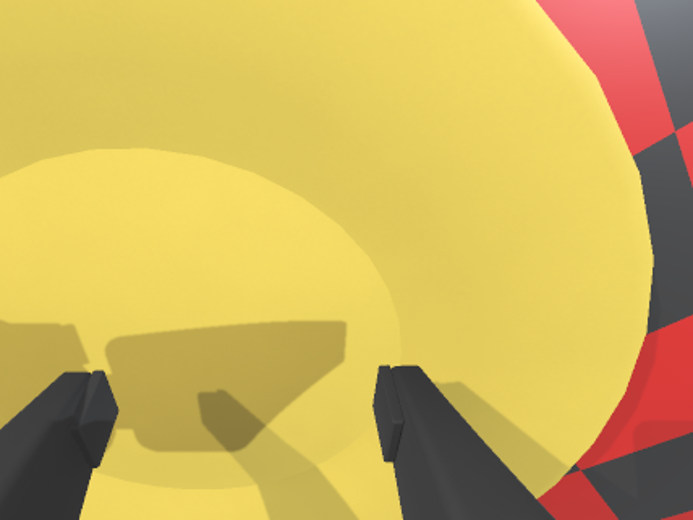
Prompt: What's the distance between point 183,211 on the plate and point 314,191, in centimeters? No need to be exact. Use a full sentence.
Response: As the crow flies, point 183,211 on the plate to point 314,191 is 3 centimeters.

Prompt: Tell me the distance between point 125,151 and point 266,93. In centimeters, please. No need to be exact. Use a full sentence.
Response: Taking depth into account, point 125,151 and point 266,93 are 3 centimeters apart.

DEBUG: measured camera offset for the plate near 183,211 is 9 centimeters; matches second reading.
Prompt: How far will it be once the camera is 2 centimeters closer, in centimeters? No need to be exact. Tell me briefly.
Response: That would be 7 centimeters.

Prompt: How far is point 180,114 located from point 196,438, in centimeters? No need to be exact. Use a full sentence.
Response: The direct distance between point 180,114 and point 196,438 works out to 10 centimeters.

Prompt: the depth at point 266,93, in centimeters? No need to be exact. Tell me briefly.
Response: Along the camera's viewing axis, point 266,93 is 7 centimeters out.

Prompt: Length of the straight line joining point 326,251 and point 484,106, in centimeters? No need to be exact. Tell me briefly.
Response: The distance from point 326,251 to point 484,106 is 4 centimeters.

